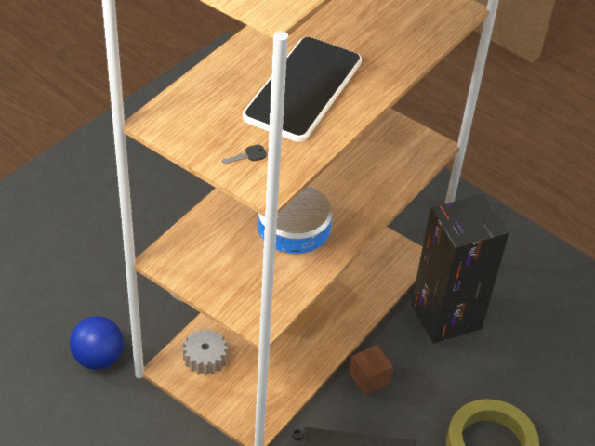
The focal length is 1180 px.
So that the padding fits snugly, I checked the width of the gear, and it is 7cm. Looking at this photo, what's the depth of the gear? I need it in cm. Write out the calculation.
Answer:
Physical size ≈ 7.0 cm (your figure)
Opposite edges: (183, 352), (227, 352)
Size in the image = 227 − 183 = 44 px
Distance from the camera = focal length × physical size / size in the image = 1180 × 7.0 / 44 = 187.7 cm
